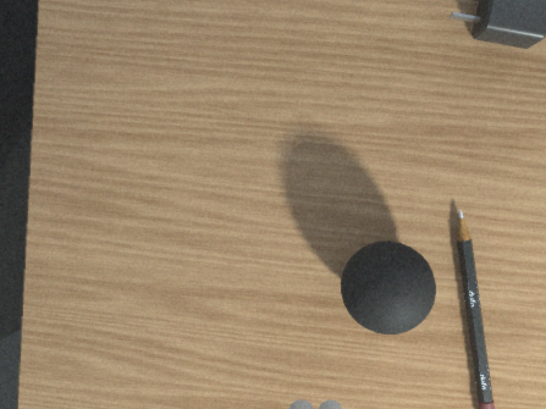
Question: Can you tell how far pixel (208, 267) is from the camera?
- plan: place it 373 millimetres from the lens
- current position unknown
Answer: 324 millimetres

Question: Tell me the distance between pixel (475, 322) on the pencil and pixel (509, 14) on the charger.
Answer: 190 millimetres

